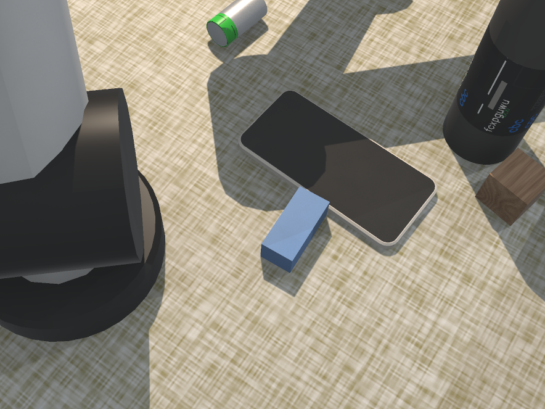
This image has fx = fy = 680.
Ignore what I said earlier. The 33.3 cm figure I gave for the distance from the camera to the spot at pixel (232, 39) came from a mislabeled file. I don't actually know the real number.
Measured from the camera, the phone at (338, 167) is 52.6 cm away.
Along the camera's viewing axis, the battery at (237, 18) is 57.3 cm out.
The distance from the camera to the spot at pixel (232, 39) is 57.8 cm.
